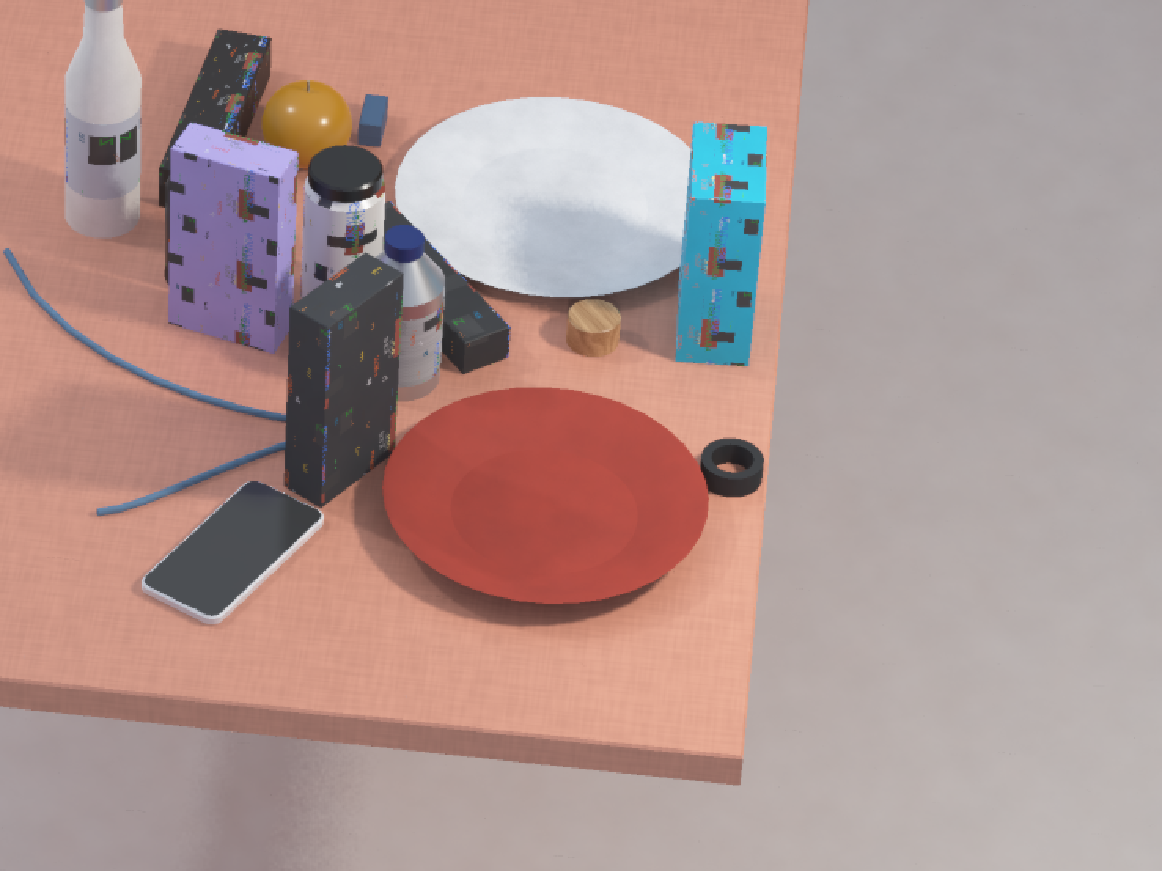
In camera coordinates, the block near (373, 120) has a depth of 4.5 m.
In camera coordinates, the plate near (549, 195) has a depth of 4.4 m.
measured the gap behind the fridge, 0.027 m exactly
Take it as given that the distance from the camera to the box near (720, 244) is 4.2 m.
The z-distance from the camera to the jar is 4.2 m.
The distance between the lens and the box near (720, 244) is 4.2 m.
